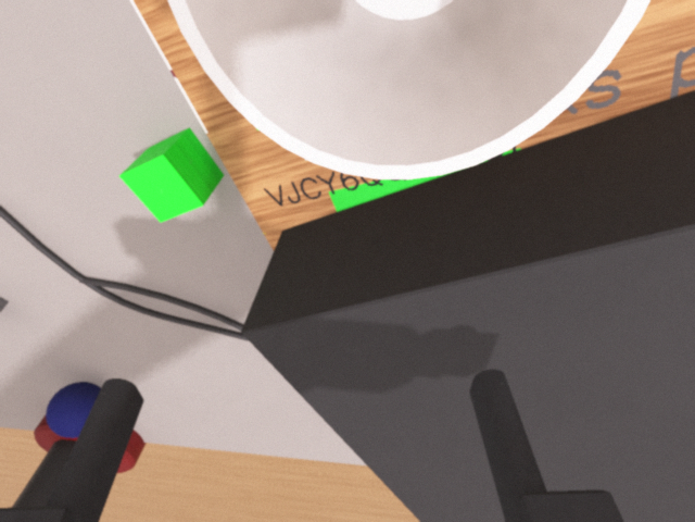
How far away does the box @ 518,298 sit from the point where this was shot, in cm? 12.2
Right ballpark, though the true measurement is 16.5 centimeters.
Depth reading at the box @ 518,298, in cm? 16.5
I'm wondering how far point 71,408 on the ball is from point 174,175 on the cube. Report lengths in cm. 31.9
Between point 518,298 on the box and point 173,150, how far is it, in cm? 17.8
